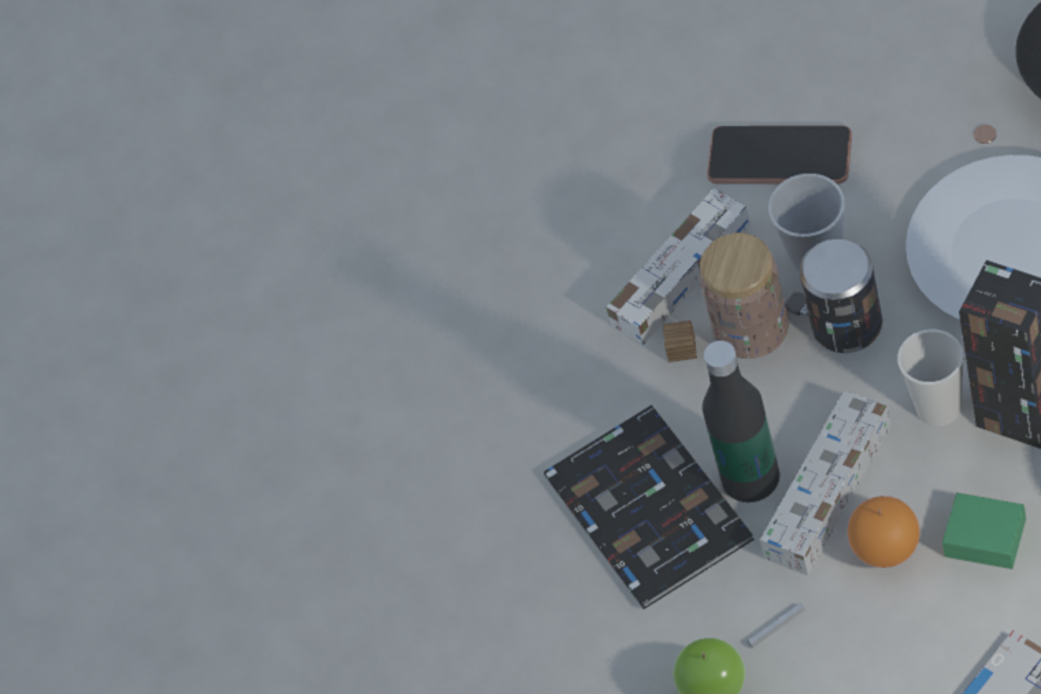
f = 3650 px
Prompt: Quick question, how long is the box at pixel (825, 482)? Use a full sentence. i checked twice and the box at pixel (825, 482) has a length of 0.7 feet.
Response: The span of the box at pixel (825, 482) along its longest direction is 0.7 feet.

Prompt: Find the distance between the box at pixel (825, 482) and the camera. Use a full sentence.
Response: Along the camera's viewing axis, the box at pixel (825, 482) is 13 feet out.

